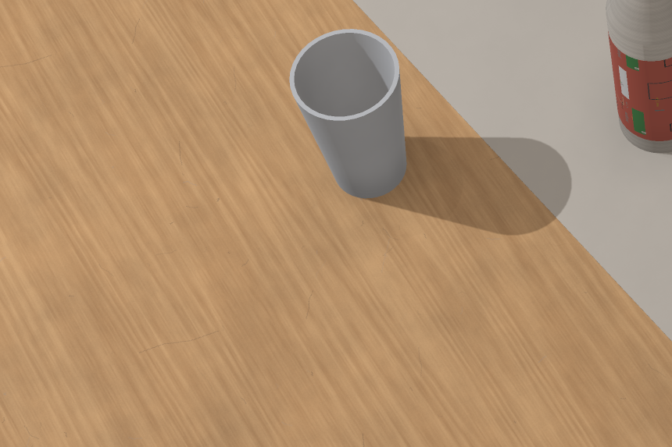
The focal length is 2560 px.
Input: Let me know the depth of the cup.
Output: Along the camera's viewing axis, the cup is 1.69 meters out.
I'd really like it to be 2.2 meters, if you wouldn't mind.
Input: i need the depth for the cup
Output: Relative to the camera, the cup sits at a depth of 1.69 meters.
